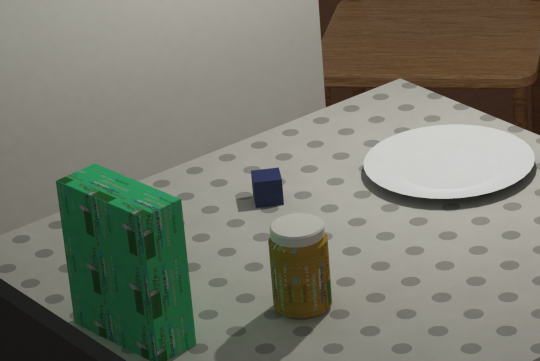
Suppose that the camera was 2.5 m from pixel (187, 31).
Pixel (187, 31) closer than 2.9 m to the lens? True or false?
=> True
